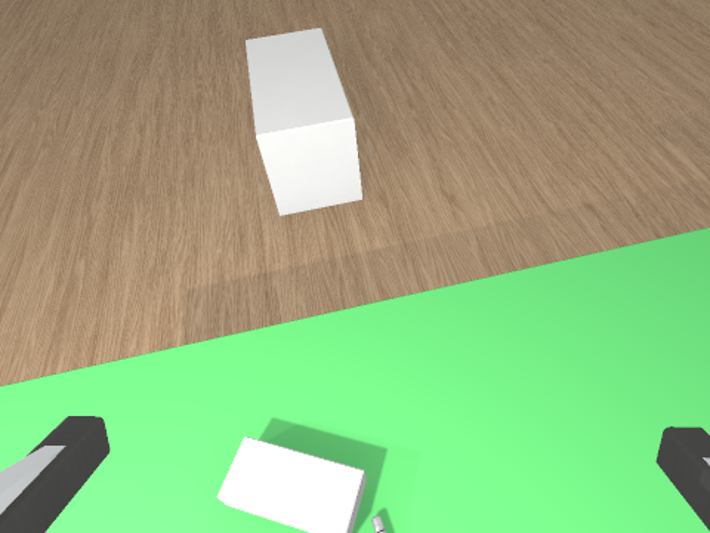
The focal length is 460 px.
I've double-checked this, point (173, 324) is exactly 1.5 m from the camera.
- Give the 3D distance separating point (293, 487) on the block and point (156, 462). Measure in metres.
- It comes to 0.14 m.
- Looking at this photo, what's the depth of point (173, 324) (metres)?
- I'll go with the given 1.5 m.
